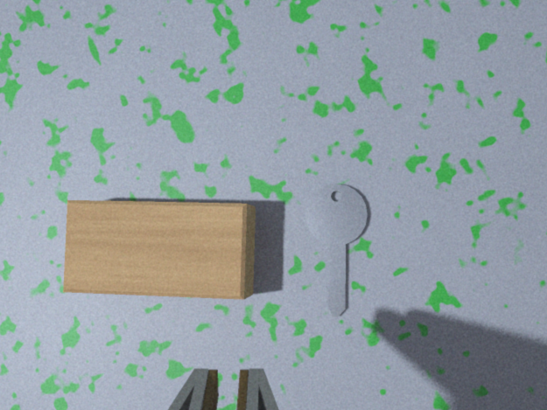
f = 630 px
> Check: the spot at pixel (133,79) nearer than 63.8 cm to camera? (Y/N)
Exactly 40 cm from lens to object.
Y
